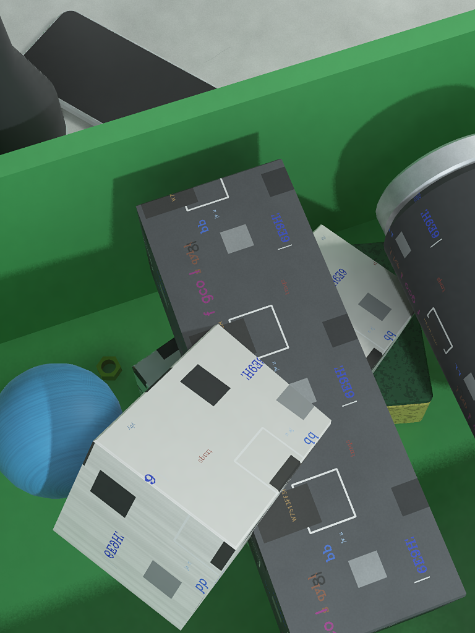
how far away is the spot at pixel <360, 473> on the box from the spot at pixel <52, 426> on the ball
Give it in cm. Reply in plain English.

About 13 cm, straight-line.

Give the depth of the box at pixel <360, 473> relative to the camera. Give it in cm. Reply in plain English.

Close to 42.6 cm.

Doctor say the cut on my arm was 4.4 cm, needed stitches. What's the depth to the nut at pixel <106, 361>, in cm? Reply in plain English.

60.8 cm or so.

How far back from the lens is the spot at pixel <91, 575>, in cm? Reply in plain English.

That's 56 cm.

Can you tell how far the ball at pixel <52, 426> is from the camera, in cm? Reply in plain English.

42.4 cm or so.

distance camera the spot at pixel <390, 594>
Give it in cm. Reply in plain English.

Approximately 40.9 cm.

